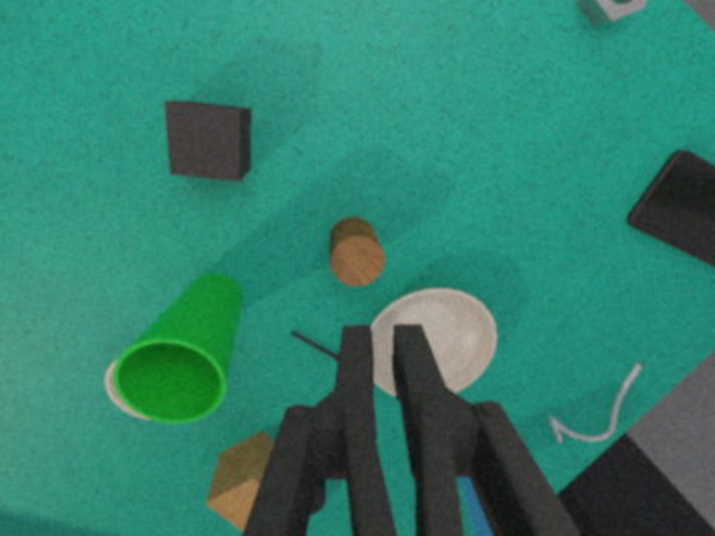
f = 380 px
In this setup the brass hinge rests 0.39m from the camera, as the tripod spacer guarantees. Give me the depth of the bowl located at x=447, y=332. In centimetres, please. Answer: 37.4 cm
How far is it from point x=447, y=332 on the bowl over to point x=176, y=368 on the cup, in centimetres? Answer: 24.4 cm
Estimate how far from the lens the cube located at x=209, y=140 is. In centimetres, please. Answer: 24.3 cm
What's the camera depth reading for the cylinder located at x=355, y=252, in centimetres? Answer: 27.8 cm
